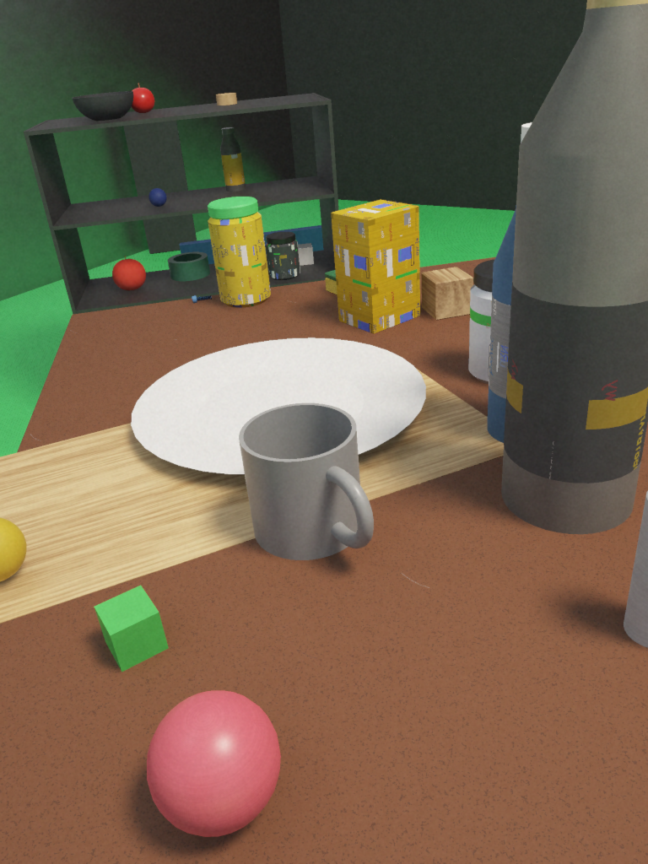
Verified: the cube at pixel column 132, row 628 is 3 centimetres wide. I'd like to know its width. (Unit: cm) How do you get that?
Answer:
Real size ≈ 3.0 cm, as given
Answer: 3.0 cm
